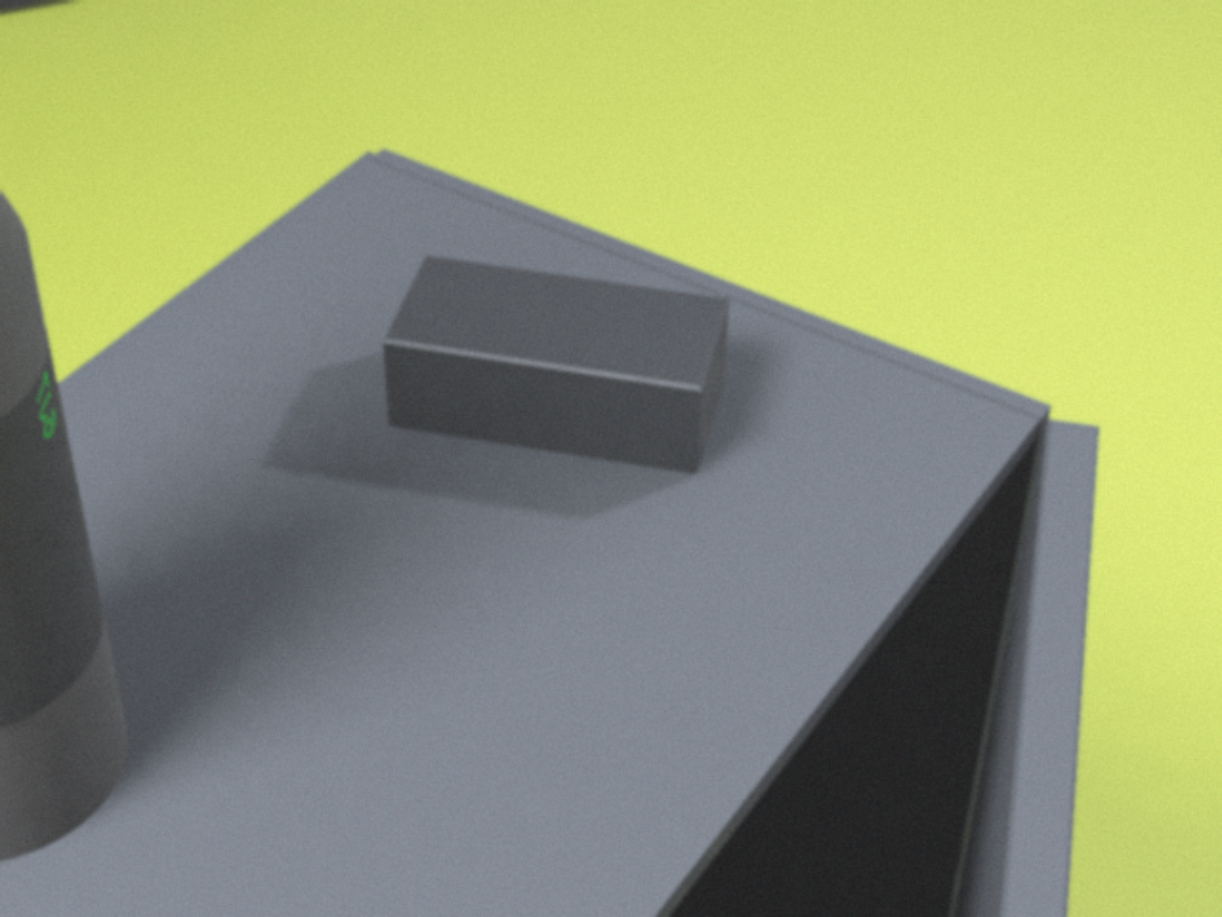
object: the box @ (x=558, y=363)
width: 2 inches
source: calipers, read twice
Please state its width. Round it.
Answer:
2 inches.
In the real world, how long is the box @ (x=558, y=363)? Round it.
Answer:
4 inches.
